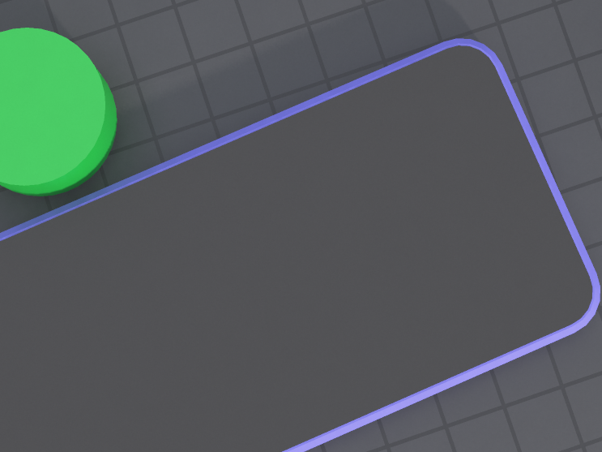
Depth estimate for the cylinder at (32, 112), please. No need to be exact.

38 centimetres

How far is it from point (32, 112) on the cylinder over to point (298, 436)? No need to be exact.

9 centimetres

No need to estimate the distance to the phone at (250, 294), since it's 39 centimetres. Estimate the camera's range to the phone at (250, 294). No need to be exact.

39 centimetres

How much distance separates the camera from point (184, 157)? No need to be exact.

39 centimetres

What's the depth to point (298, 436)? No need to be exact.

39 centimetres

